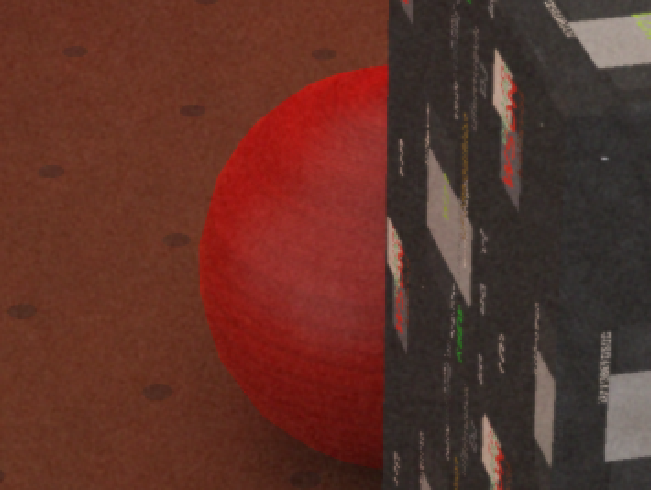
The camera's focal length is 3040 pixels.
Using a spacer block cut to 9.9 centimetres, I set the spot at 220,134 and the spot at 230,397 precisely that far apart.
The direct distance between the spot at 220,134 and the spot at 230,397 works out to 9.9 centimetres.
